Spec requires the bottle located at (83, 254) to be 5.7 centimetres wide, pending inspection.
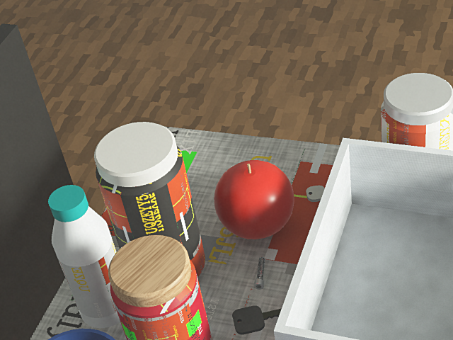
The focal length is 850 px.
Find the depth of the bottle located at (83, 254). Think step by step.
Physical size ≈ 4.7 cm
Edges: (60, 265), (114, 247)
Size in the image = √((114 - 60)² + (265 - 247)²) = 57 px
Distance from the camera = focal length × physical size / size in the image = 850 × 4.7 / 57 = 70.1 cm
